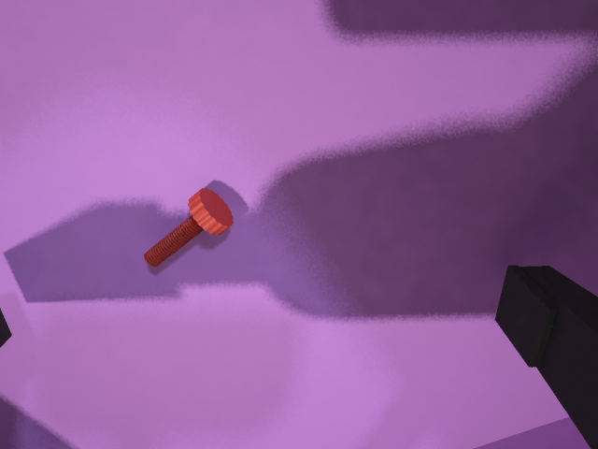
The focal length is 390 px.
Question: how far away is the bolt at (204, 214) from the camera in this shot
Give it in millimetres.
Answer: 75 mm

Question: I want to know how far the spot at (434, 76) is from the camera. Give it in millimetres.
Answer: 73 mm

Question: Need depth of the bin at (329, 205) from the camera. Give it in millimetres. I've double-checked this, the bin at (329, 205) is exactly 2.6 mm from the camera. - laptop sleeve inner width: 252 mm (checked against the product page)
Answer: About 85 mm, going by the photo. Is 2.6 mm a typo?

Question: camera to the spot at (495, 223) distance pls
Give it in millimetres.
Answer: 87 mm

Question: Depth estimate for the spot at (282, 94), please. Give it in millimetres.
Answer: 74 mm

